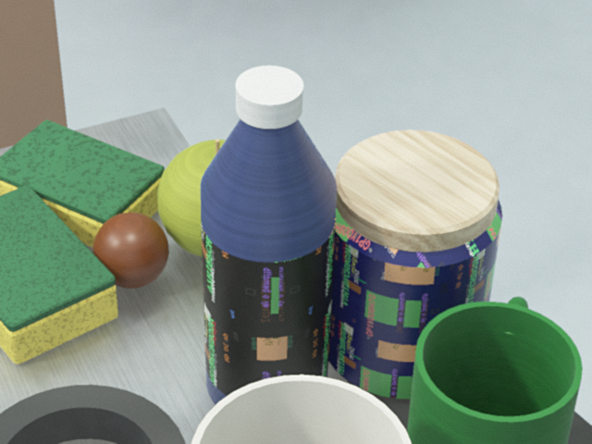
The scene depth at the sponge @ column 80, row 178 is 83.5 cm.
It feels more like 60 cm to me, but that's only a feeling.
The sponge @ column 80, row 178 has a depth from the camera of 83.5 cm.
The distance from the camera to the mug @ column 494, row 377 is 68.6 cm.
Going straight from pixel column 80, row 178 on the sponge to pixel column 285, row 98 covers 24.6 cm.
